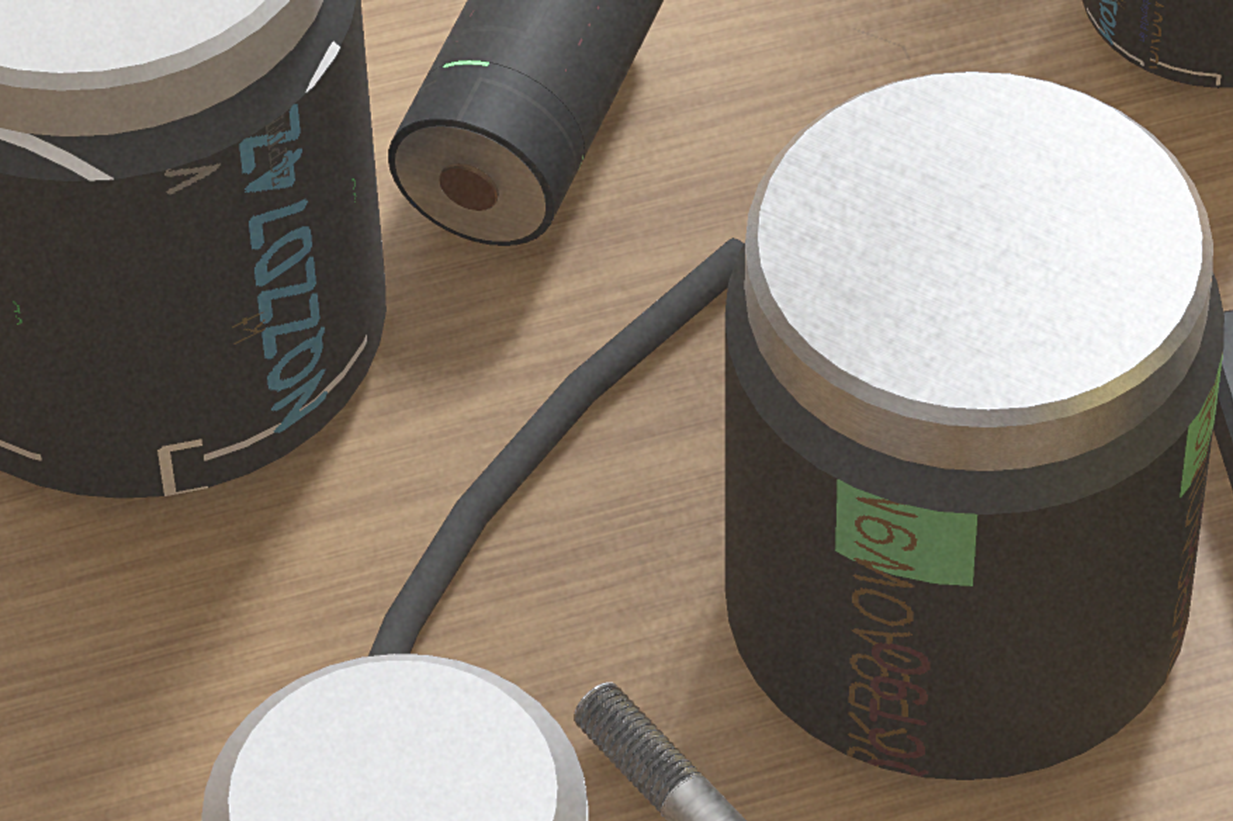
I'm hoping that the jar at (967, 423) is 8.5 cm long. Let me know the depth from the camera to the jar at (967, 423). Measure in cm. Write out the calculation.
Physical span ≈ 12.1 cm
Edge pixels: (974, 72), (974, 779)
Span in the image = 779 - 72 = 707 px
Focal length ≈ 4790 px
Depth = focal length × physical span / span in the image = 4790 × 12.1 / 707 = 82.0 cm
